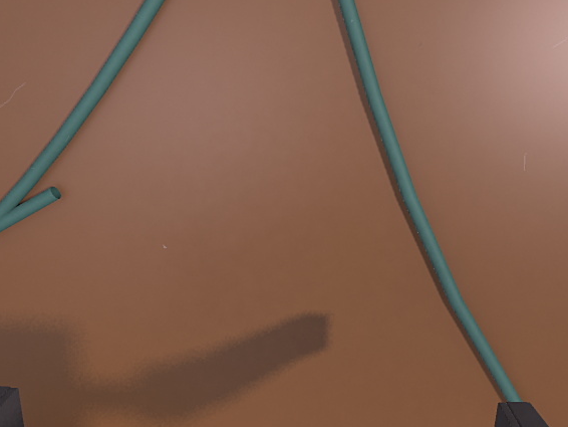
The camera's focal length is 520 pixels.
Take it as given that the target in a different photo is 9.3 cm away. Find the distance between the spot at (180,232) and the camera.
18.6 cm
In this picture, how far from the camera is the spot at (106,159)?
18.1 cm
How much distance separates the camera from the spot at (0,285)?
19.7 cm
